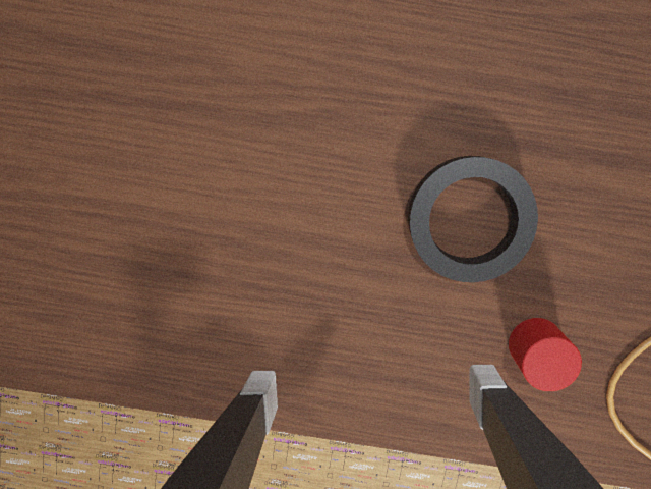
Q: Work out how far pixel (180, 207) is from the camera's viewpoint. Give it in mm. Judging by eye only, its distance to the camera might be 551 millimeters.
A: Around 473 millimeters.
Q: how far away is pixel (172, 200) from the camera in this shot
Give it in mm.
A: Estimated at 472 millimeters.
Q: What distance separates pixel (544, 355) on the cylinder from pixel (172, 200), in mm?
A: roughly 356 millimeters
